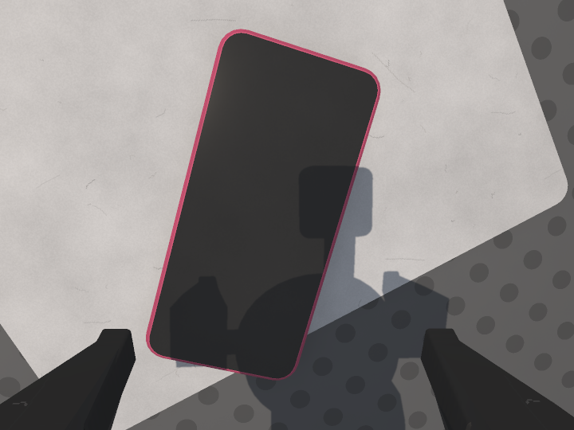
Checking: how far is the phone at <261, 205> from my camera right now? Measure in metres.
around 0.212 m
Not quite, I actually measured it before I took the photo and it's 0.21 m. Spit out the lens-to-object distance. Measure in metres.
0.21 m
